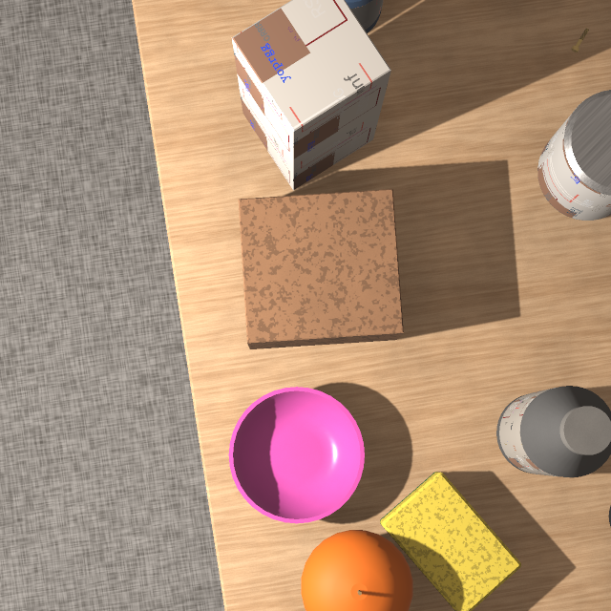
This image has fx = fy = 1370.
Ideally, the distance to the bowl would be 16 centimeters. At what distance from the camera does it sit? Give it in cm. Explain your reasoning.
Real span ≈ 9.7 cm
Edge pixels: (229, 454), (364, 454)
Span in the image = 364 − 229 = 135 px
Depth = focal length × real span / span in the image = 1370 × 9.7 / 135 = 98.4 cm
